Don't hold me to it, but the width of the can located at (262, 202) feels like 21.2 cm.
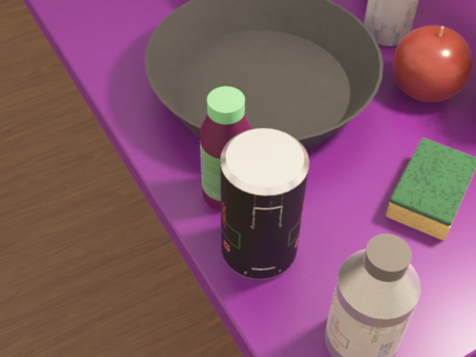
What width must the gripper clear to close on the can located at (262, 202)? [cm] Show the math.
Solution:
Distance ≈ 53.6 cm
Edge pixels: (221, 204), (303, 204)
Apparent size = 303 − 221 = 82 px
Focal length ≈ 700 px
Real size = distance × apparent size ÷ focal length = 53.6 × 82 ÷ 700 = 6.3 cm
